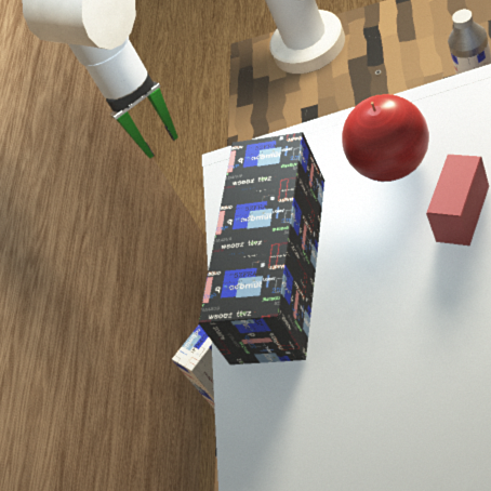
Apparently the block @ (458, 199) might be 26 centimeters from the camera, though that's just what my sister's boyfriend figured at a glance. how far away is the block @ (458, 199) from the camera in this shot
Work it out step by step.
True size ≈ 7.8 cm
Endpoints: (443, 243), (471, 156)
Size in pixels = √((471 − 443)² + (243 − 156)²) = 91 px
Focal length ≈ 940 px
Distance = focal length × true size / size in pixels = 940 × 7.8 / 91 = 80.6 cm
